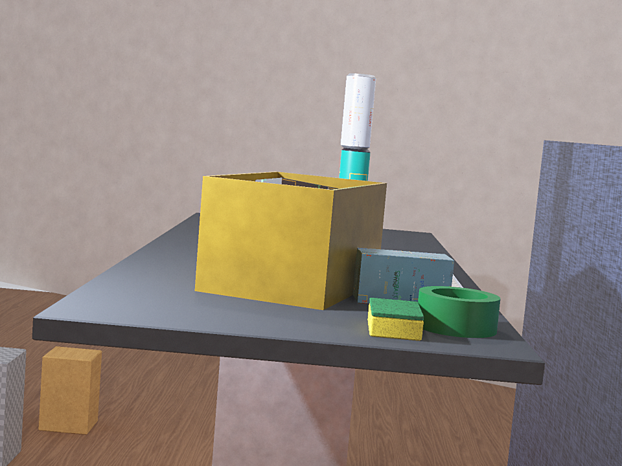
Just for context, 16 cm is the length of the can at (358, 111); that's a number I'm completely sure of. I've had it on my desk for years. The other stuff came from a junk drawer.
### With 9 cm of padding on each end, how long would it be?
Going by the figure you gave, it's 34 cm.

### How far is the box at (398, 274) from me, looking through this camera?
171 cm.

